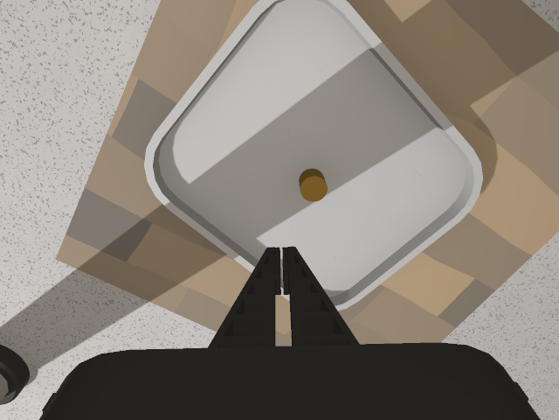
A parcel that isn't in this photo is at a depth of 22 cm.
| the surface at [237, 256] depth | 34 cm |
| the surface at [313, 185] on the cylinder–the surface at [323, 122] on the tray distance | 5.6 cm |
